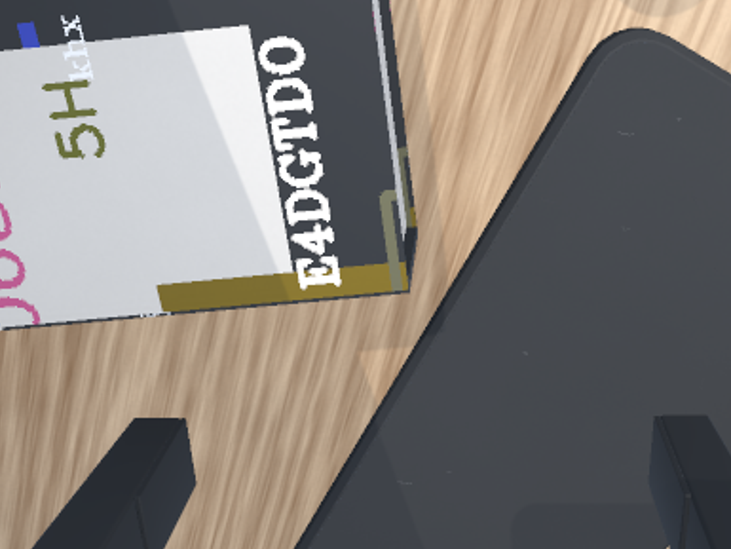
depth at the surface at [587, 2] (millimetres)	151
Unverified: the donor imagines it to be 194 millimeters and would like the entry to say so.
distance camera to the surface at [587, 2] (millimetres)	151
